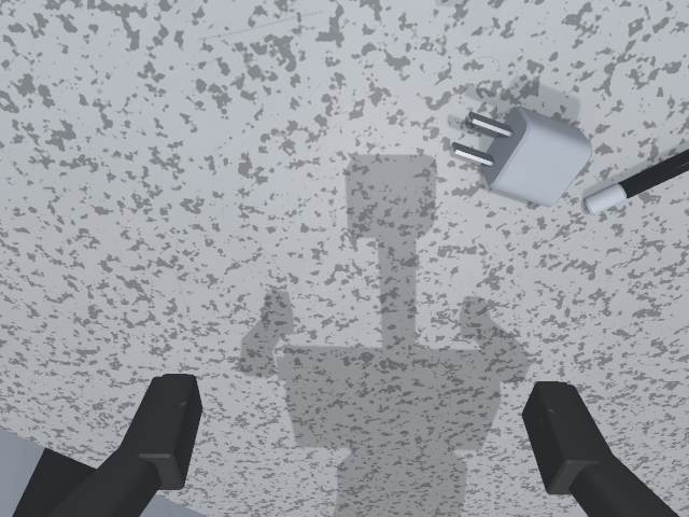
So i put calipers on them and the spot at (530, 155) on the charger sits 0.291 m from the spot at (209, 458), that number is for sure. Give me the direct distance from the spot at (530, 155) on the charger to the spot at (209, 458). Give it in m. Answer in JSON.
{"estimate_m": 0.291}
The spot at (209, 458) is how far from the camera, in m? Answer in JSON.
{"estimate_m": 0.351}
